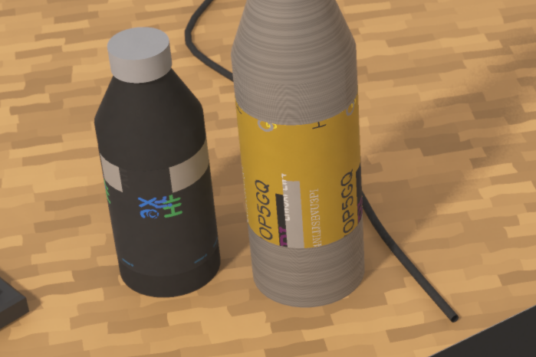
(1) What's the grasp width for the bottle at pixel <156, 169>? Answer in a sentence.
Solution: For the bottle at pixel <156, 169>, the width is 53 millimetres.
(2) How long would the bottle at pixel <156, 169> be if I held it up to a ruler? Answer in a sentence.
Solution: The longest visible dimension of the bottle at pixel <156, 169> is 146 millimetres.
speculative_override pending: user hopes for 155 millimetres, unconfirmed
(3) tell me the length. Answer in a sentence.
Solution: The overall length of the bottle at pixel <156, 169> works out to 146 millimetres.
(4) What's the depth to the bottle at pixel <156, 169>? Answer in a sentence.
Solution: The z-distance from the camera to the bottle at pixel <156, 169> is 747 millimetres.
